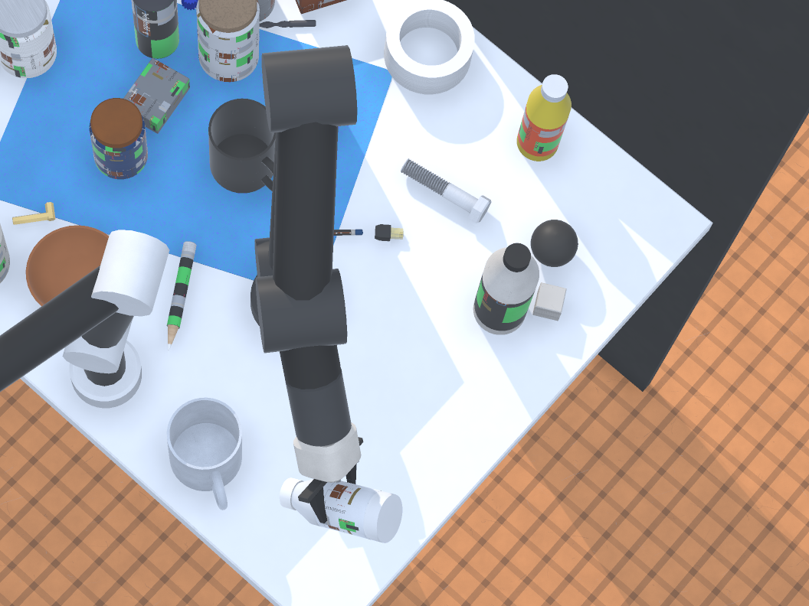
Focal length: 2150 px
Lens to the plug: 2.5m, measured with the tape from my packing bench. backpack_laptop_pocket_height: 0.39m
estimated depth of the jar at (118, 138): 2.4m
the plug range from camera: 2.5m
